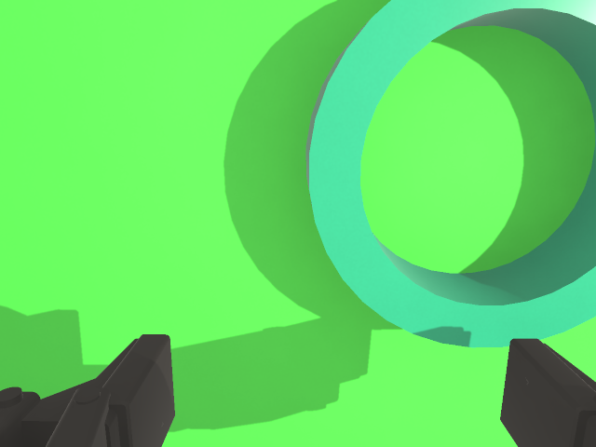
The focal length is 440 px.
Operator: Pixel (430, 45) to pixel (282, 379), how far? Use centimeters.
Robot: ~11.9cm
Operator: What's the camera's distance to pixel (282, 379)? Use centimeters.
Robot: ~15.5cm
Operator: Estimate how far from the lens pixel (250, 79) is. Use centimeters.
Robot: ~12.8cm
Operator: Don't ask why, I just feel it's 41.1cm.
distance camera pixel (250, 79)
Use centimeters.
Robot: ~12.8cm
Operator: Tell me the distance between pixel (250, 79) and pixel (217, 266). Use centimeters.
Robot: ~6cm
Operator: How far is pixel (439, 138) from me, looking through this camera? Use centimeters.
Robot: ~13.4cm
